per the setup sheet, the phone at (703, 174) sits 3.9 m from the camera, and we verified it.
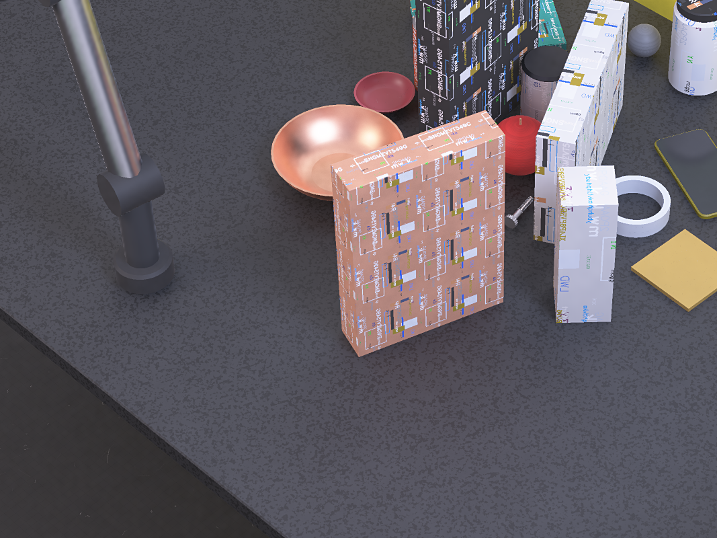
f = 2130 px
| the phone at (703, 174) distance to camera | 3.9 m |
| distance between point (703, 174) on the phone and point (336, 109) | 0.69 m |
